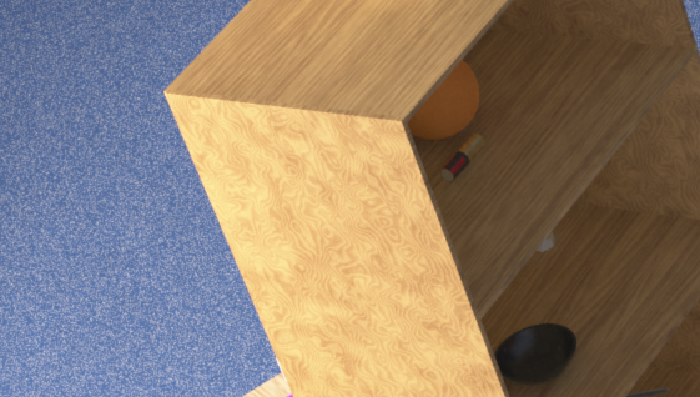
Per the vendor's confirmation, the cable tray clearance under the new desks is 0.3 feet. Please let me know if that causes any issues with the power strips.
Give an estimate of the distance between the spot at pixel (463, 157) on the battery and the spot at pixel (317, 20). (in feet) 0.7 feet
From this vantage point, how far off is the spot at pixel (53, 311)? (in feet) 17 feet
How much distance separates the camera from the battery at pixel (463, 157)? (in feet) 9 feet
